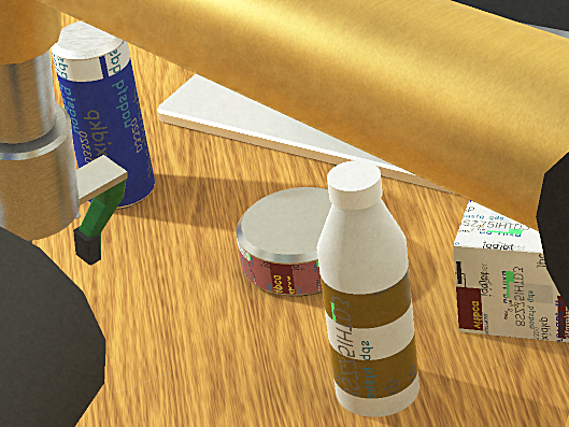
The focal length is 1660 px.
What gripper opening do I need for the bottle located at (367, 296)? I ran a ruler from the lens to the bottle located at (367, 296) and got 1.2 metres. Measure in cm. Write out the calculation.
Distance from the camera = 120.0 cm (from the question)
Opposite edges: (322, 293), (410, 284)
Span in pixels = √((410 - 322)² + (293 - 284)²) = 88 px
Actual span = distance from the camera · span in pixels / focal length = 120.0 · 88 / 1660 = 6.4 cm
